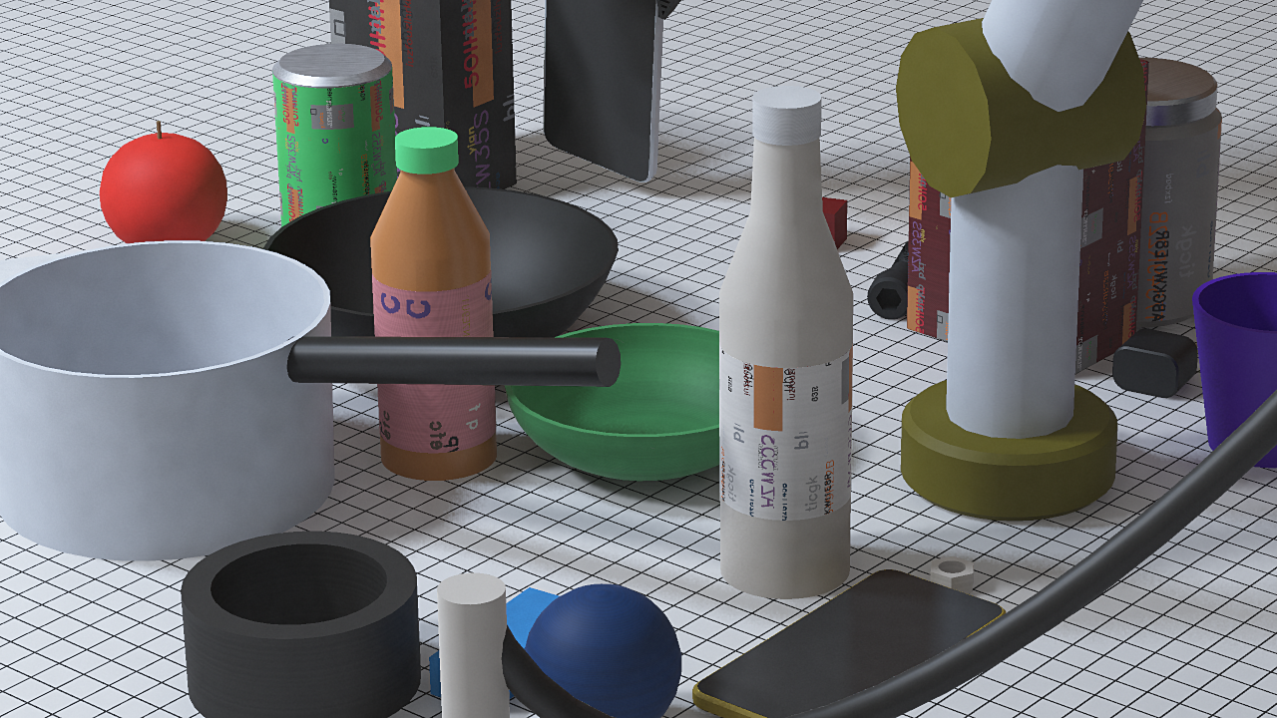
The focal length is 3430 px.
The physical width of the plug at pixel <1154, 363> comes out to 0.04 m.
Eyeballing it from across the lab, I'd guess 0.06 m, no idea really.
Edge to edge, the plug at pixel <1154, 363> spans 0.04 m.
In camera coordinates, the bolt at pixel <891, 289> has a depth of 1.86 m.
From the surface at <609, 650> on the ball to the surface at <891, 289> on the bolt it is 0.5 m.
